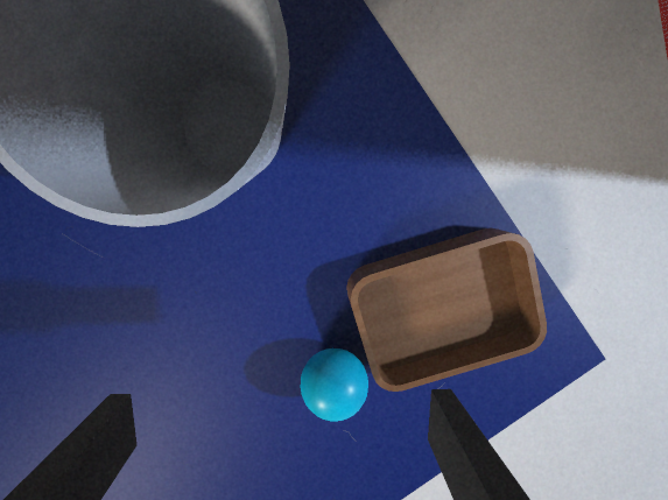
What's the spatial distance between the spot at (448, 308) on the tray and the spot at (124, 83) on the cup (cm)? Approx. 20.2 centimetres
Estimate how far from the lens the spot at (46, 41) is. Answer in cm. Approx. 9.7 centimetres
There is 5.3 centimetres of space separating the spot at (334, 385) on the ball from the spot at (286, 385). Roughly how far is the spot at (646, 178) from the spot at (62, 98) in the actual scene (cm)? Approx. 29.6 centimetres
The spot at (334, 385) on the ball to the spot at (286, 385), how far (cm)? 5.3 centimetres
